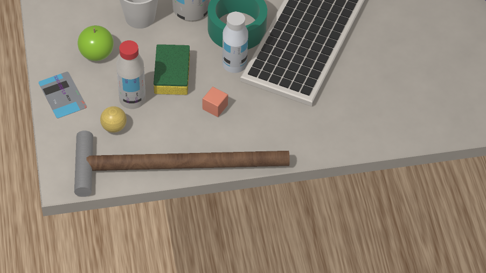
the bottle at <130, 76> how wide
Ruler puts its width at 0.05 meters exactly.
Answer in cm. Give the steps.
True size = 5.0 cm (your figure)
No estimate is needed, so the answer is 5.0 cm.
